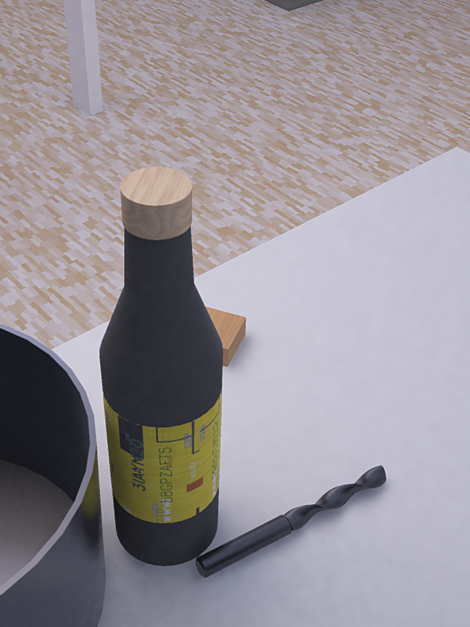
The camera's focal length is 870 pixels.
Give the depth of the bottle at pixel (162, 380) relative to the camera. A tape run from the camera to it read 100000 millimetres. About 400 millimetres, going by the photo. Is 100000 millimetres a typo?
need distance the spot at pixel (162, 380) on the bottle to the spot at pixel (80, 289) approximately 1466 millimetres
